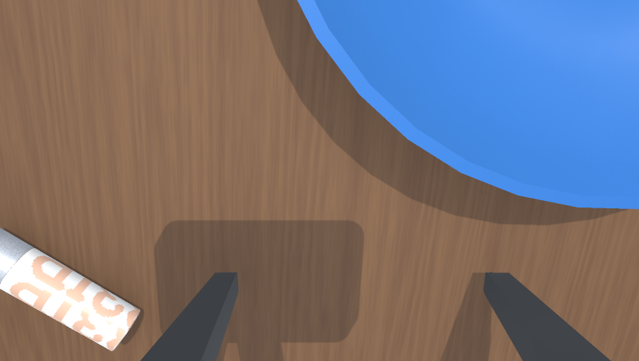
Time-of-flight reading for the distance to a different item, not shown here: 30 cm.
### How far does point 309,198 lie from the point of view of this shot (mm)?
137 mm

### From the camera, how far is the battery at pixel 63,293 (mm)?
133 mm

